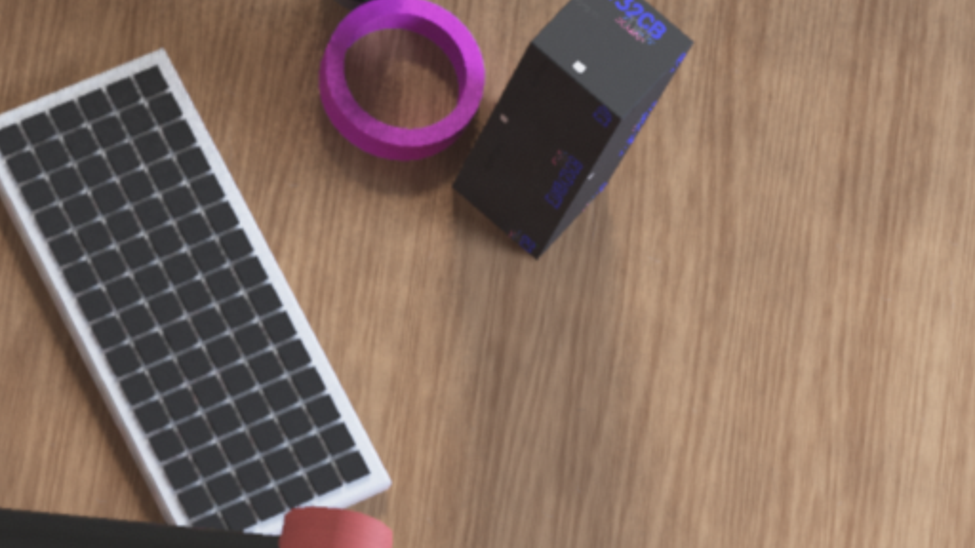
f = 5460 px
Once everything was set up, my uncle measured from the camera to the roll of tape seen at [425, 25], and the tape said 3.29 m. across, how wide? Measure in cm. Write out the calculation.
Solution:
Distance from the camera ≈ 329.0 cm (as stated)
Opposite edges: (329, 42), (472, 114)
Size in the image = sqrt((472 - 329)^2 + (114 - 42)^2) = 160 px
Real size = distance from the camera * size in the image / focal length = 329.0 * 160 / 5460 = 9.6 cm
